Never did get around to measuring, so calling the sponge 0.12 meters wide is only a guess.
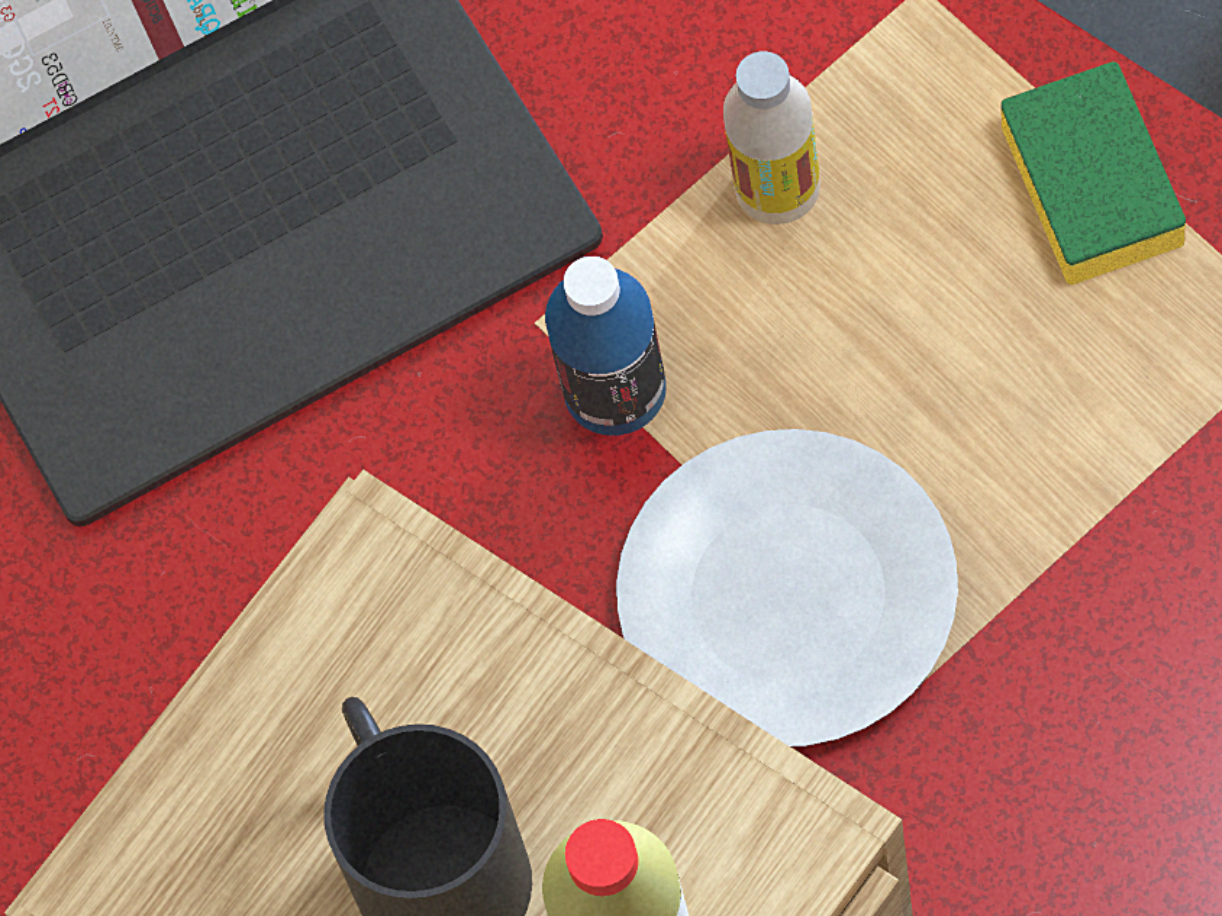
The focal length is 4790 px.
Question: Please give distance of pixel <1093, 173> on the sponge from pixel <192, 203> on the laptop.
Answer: Between pixel <1093, 173> on the sponge and pixel <192, 203> on the laptop, the distance is 0.53 meters.

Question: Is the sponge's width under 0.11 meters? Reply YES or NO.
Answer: YES

